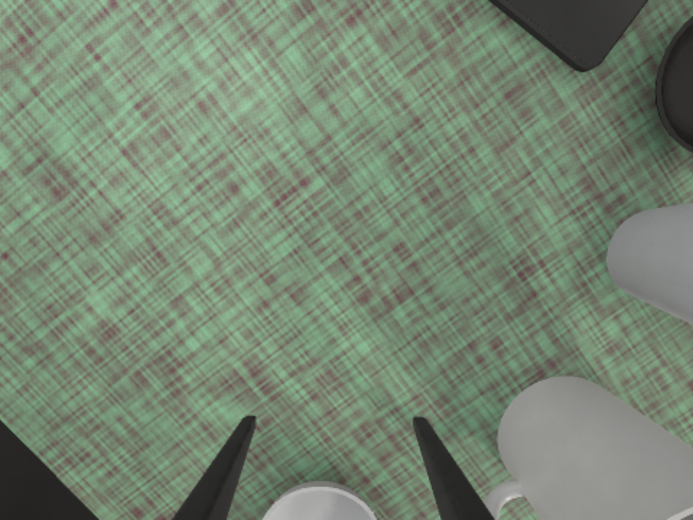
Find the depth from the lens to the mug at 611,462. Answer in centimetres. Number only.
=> 18
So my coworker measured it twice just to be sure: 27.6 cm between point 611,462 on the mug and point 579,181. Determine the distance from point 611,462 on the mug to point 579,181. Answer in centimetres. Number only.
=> 27.6
